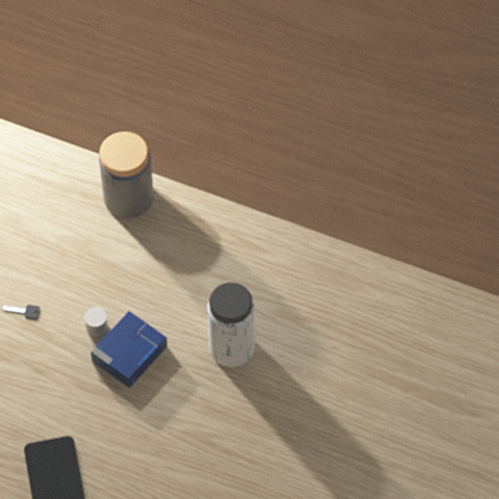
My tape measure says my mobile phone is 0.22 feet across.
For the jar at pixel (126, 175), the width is 0.2 feet.
